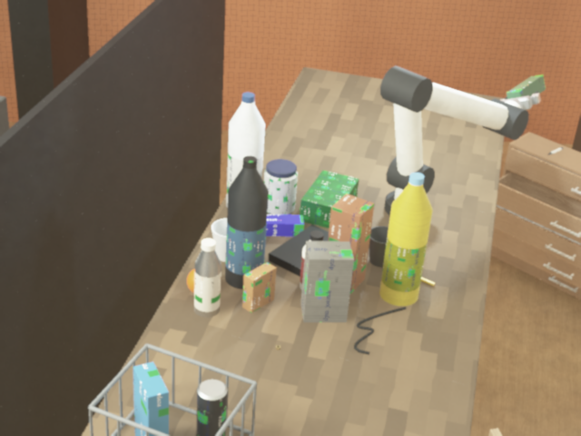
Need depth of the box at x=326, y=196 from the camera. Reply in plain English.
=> I'd say 2.41m.
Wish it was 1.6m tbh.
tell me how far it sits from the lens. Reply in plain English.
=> That's 2.41m.
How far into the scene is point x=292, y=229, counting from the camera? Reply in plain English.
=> 2.35m from the camera.
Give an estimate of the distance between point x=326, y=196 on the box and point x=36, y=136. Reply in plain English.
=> Estimated: 0.75m.
